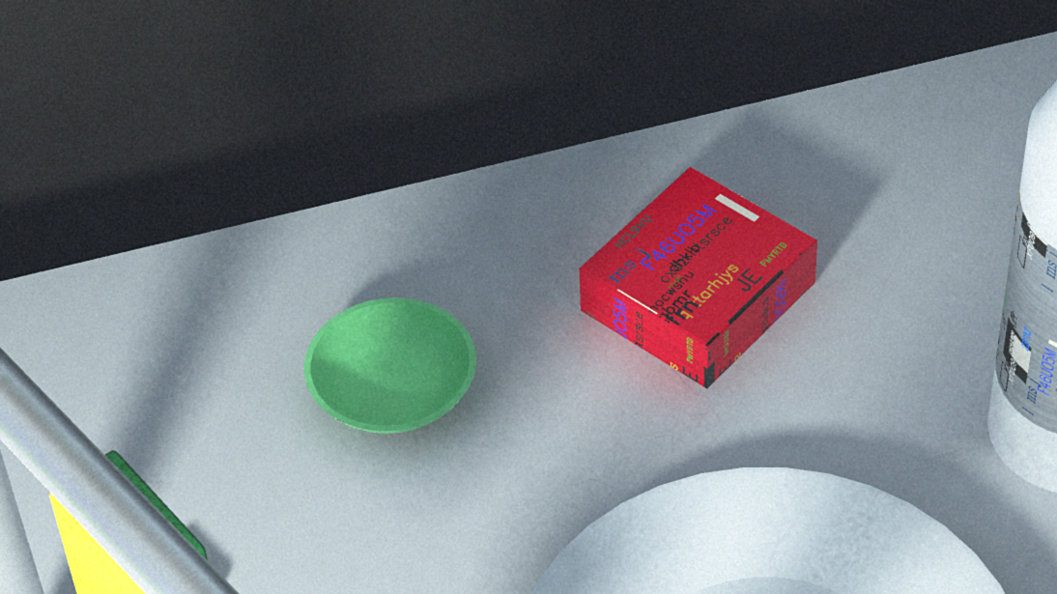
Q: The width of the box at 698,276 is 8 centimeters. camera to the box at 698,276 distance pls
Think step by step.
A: Real span = 8.0 cm (given)
Endpoints: (630, 341), (763, 209)
Apparent span = √((763 − 630)² + (341 − 209)²) = 187 px
Focal length ≈ 2800 px
Distance from the camera = focal length × real span ÷ apparent span = 2800 × 8.0 ÷ 187 = 119.8 cm
